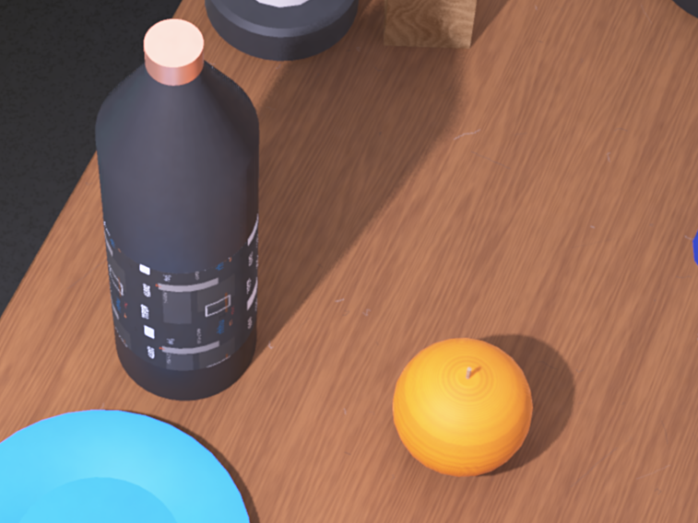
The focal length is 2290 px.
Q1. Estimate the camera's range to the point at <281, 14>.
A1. 1.51 m.

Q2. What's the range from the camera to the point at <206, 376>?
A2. 1.37 m.

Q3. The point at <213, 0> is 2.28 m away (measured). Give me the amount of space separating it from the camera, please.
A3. 2.28 m.

